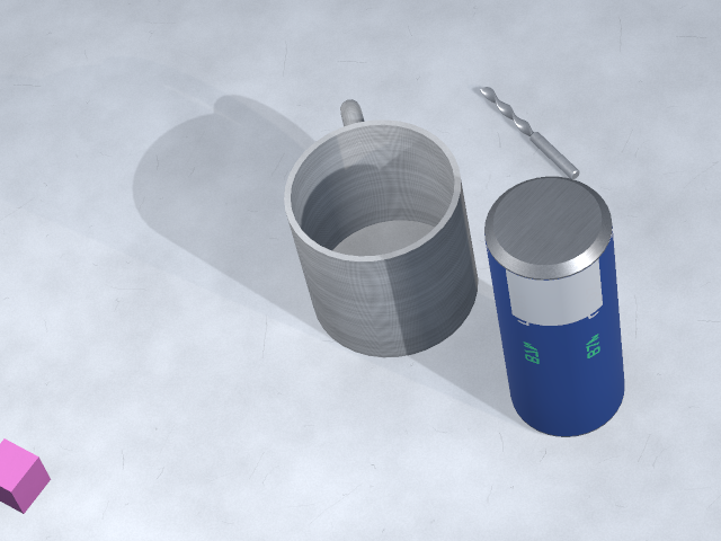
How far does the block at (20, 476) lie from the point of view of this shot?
0.944 m
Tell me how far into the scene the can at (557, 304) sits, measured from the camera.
0.847 m
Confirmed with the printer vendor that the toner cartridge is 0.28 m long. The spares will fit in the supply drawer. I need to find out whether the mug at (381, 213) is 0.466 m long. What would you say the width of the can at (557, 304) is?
0.052 m
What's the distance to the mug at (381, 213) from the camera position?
1.015 m
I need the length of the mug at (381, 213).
0.124 m
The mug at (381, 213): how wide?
0.08 m
